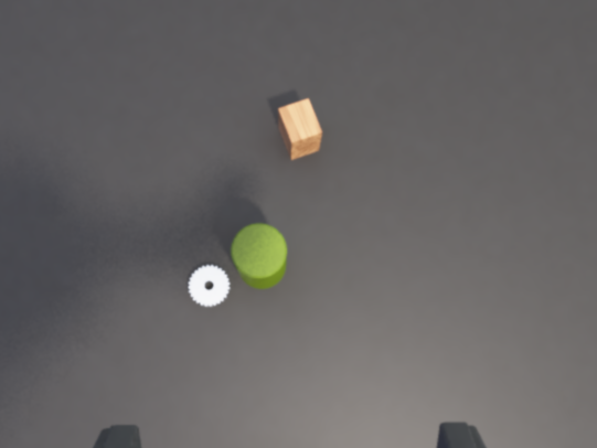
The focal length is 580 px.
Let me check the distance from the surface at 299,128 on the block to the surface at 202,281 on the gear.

131 mm.

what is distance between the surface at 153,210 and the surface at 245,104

111 mm.

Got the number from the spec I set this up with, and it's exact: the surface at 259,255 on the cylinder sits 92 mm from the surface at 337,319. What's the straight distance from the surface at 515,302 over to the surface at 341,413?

156 mm.

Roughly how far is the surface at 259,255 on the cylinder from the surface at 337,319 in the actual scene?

92 mm.

